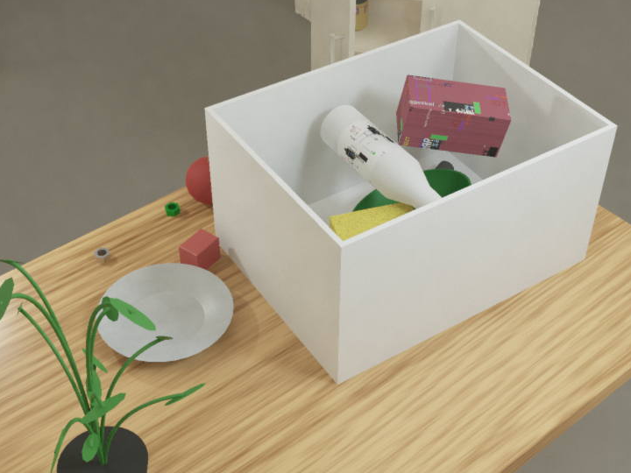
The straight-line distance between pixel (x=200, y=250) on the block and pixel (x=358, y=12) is 1429mm.
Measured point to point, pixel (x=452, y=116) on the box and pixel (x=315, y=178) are 254mm apart.
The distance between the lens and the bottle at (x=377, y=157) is 1235mm.
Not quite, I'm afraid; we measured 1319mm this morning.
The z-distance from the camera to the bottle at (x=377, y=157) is 1319mm.
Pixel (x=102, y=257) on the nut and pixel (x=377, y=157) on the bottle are 420mm apart.
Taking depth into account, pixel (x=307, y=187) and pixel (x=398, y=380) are 362mm apart.
